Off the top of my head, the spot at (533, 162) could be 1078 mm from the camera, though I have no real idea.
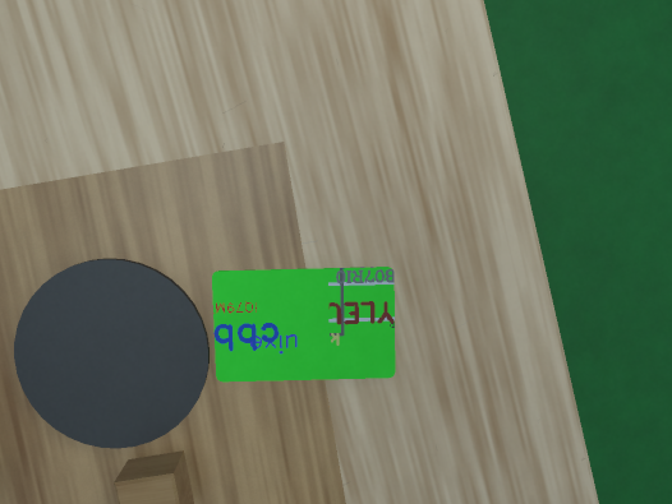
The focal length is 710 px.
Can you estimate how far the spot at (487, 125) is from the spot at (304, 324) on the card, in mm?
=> Somewhere around 126 mm.
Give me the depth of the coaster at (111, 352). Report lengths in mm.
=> About 331 mm from the camera.
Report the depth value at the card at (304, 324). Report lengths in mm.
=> Somewhere near 335 mm.
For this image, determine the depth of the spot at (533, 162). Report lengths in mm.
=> 1025 mm, roughly.
